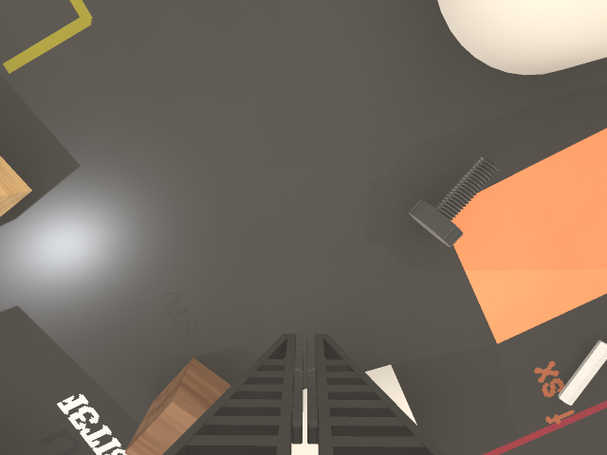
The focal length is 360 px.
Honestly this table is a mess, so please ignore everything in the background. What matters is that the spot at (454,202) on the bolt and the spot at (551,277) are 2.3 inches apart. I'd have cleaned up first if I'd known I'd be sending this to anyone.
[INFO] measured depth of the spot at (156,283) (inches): 5.6
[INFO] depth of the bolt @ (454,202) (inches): 4.9
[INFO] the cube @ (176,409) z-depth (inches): 4.9
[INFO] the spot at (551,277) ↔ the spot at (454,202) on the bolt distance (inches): 2.3
